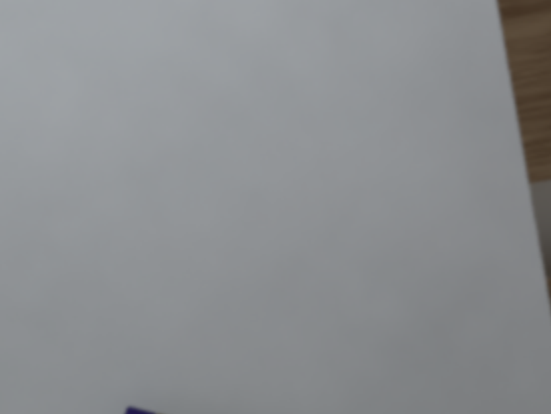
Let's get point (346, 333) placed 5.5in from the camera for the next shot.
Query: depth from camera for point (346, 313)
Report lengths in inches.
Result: 7.9
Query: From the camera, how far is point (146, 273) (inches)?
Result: 7.5
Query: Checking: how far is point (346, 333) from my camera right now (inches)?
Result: 7.9
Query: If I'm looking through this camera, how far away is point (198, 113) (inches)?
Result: 7.7
